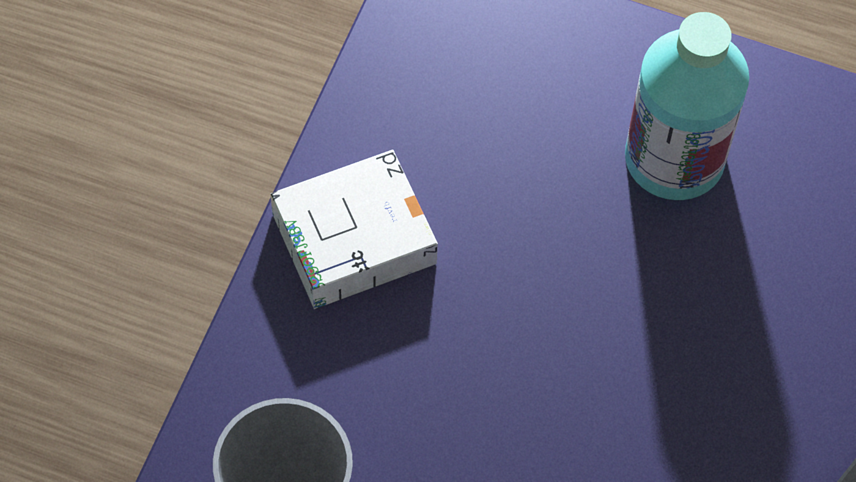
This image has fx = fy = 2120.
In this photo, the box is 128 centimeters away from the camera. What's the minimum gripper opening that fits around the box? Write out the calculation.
Depth ≈ 128.0 cm (given)
Opposite edges: (289, 252), (418, 204)
Size in the image = √((418 − 289)² + (252 − 204)²) = 138 px
Real size = depth × size in the image ÷ focal length = 128.0 × 138 ÷ 2120 = 8.3 cm
